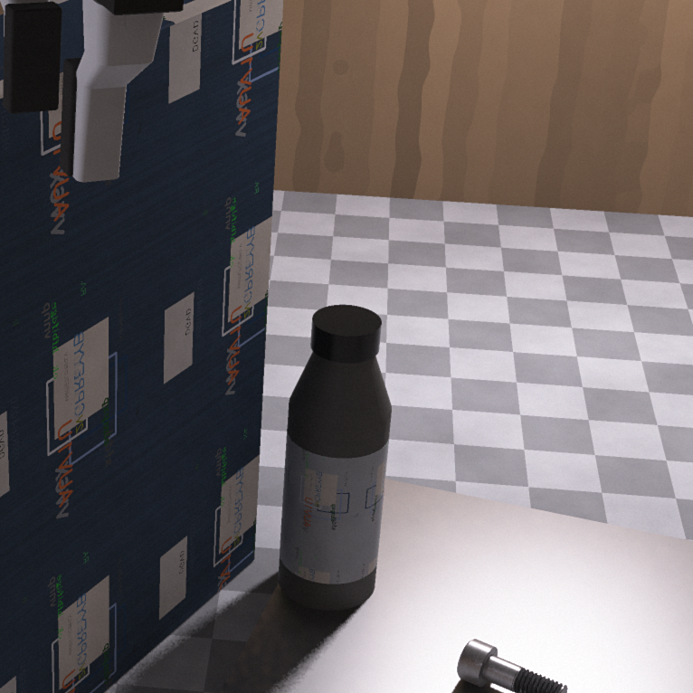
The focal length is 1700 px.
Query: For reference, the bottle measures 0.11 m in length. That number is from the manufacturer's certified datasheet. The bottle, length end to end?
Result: 0.11 m
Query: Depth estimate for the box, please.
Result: Approx. 0.477 m
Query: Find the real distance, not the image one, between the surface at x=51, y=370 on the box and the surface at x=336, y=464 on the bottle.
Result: Approx. 0.132 m
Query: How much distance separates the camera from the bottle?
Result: Approx. 0.571 m
